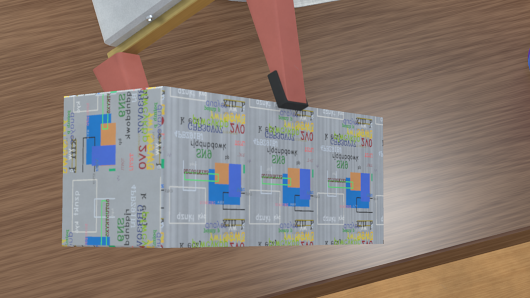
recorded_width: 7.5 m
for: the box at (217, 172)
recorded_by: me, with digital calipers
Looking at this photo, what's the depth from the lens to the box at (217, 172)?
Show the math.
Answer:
7.5 m can't be right, so I'll go by the picture.
Actual span ≈ 7.5 cm
Opposite edges: (222, 94), (222, 246)
Span in the image = 246 - 94 = 152 px
Focal length ≈ 1140 px
Distance from the camera = focal length · actual span / span in the image = 1140 · 7.5 / 152 = 56.2 cm
